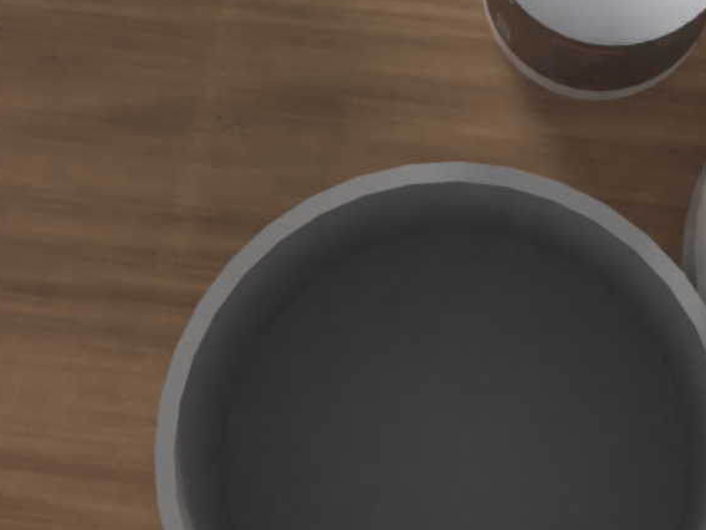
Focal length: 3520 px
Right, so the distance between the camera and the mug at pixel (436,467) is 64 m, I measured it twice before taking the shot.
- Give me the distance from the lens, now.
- Roughly 64.3 cm. The 64 m figure must have the wrong number or unit.
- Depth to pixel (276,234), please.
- 54 cm
